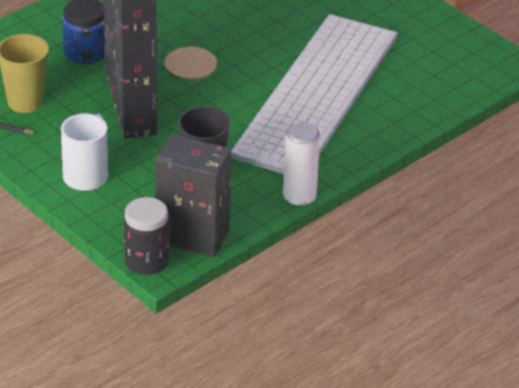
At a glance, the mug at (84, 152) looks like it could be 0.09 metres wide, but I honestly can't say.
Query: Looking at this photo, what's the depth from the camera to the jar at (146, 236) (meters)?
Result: approximately 3.11 metres
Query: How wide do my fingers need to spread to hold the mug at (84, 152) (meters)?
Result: approximately 0.07 metres
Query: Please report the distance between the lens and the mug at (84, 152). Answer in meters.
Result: approximately 3.27 metres
